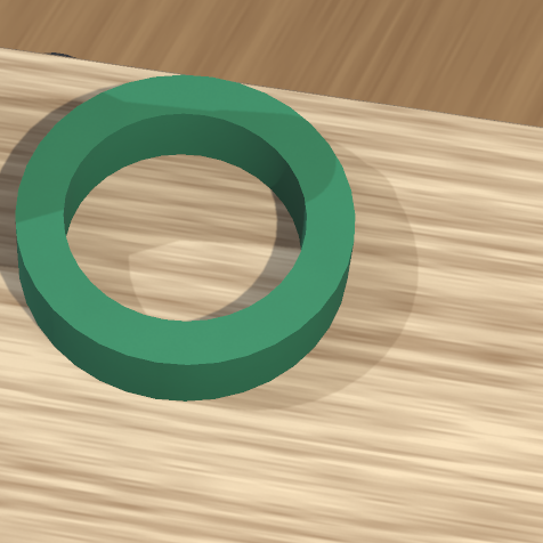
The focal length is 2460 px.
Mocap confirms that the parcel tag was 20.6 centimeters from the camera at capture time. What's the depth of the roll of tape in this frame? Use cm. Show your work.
Physical size ≈ 10.5 cm
Edge pixels: (16, 238), (354, 238)
Apparent size = 354 - 16 = 338 px
Distance = focal length · physical size / apparent size = 2460 · 10.5 / 338 = 76.4 cm
